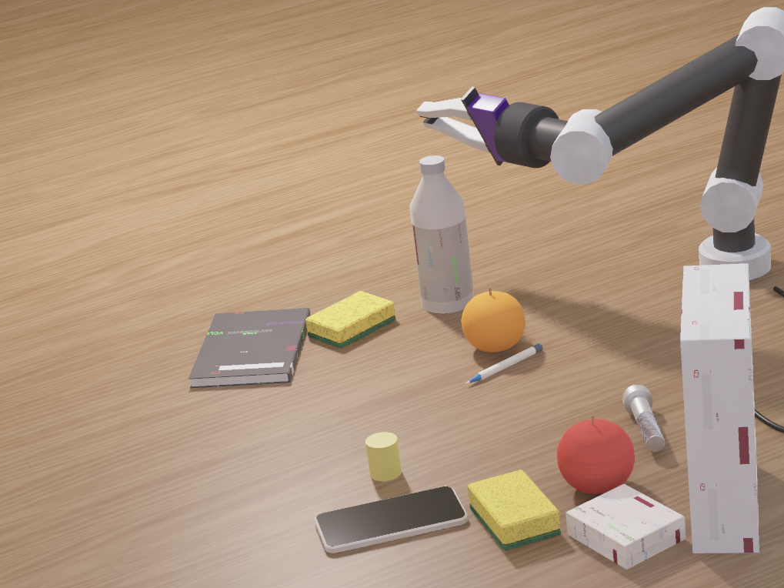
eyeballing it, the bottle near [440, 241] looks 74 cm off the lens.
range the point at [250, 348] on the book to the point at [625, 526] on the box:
64 cm
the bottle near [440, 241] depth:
232 cm
